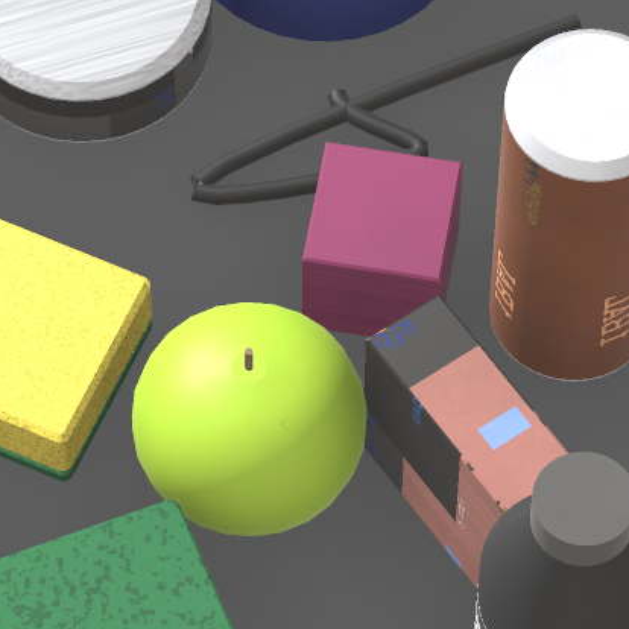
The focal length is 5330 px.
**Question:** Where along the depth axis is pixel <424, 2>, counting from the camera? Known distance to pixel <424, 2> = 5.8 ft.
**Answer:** From what you told me, 5.8 ft.

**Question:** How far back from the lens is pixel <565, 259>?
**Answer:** The depth is 5.4 ft.

